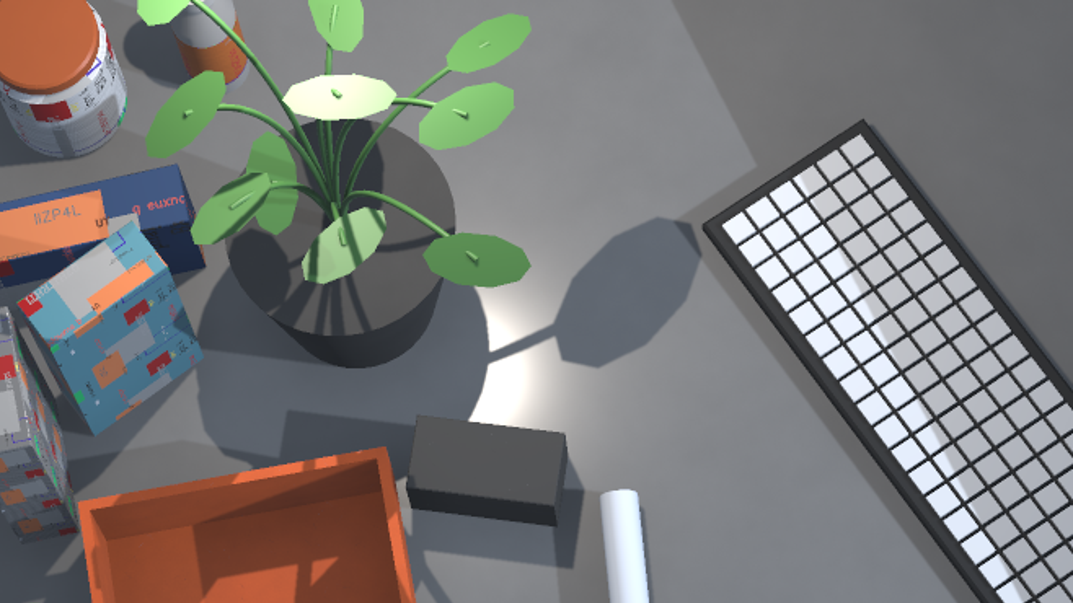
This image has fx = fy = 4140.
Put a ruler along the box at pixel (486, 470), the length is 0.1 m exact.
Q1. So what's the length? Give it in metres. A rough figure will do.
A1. 0.1 m

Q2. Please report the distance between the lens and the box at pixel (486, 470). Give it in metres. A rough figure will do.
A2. 2.7 m

